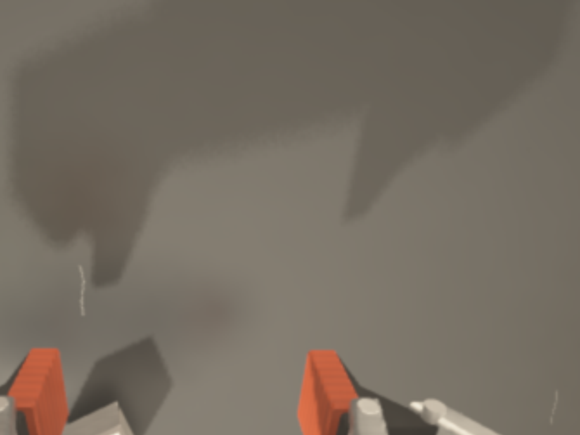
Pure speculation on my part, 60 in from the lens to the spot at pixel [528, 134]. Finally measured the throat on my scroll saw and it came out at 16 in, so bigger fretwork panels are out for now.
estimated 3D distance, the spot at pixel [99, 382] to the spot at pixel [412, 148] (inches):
6
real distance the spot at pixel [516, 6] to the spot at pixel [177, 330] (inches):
7
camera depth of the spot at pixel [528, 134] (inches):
8
